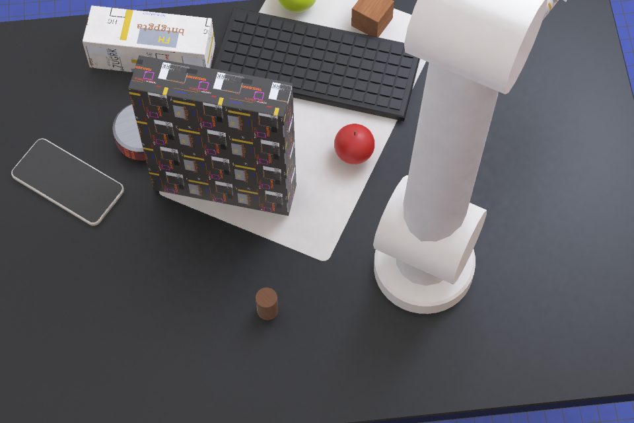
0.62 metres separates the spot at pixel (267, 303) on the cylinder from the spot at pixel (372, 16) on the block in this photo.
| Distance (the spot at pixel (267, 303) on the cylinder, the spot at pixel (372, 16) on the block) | 0.62 metres |
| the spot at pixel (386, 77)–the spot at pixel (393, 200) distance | 0.42 metres |
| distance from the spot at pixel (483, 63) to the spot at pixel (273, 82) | 0.49 metres |
